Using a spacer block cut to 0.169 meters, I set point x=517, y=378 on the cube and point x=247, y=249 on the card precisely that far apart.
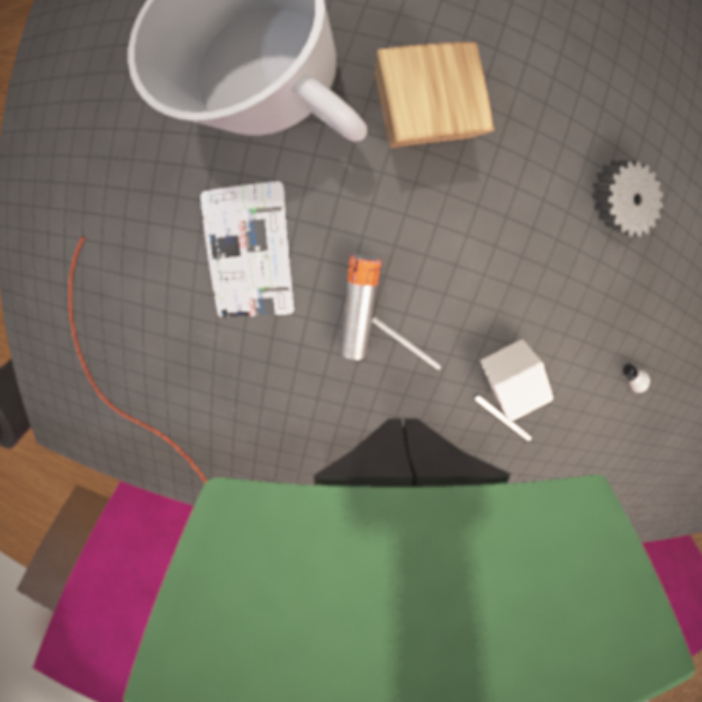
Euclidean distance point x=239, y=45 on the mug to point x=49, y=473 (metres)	2.143
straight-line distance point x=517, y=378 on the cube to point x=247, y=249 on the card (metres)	0.169
